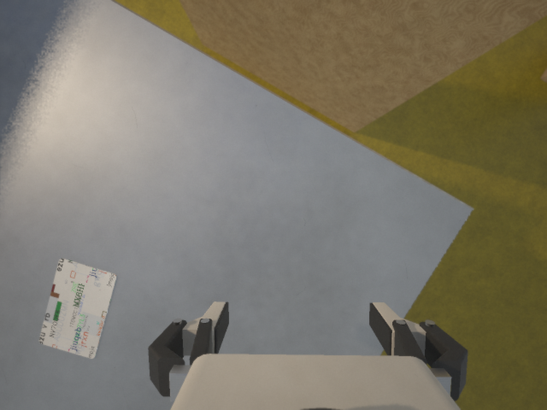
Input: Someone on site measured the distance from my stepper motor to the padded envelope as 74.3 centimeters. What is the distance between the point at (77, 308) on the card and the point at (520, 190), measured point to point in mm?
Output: About 1425mm.
